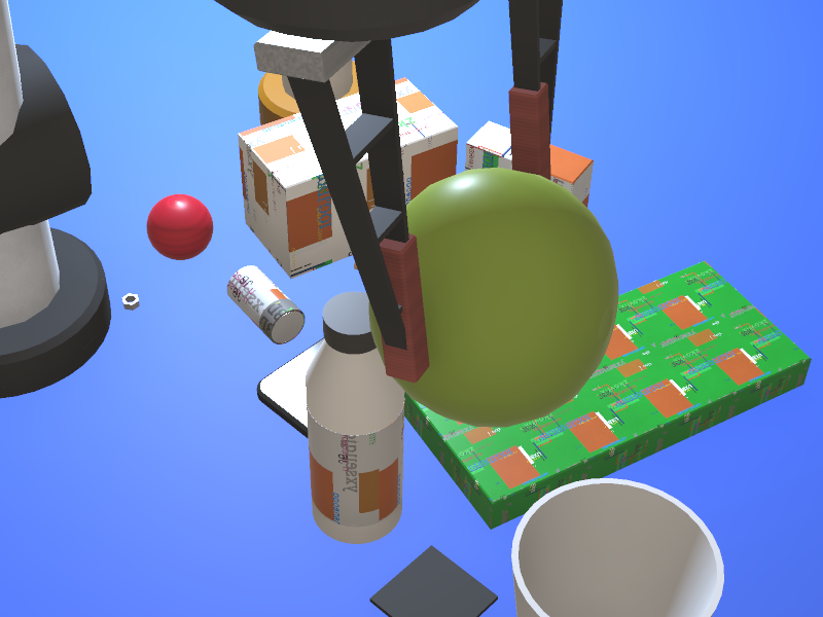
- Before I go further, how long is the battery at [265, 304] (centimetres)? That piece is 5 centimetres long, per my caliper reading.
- 5 cm
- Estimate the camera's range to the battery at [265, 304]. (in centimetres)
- around 75.3 cm
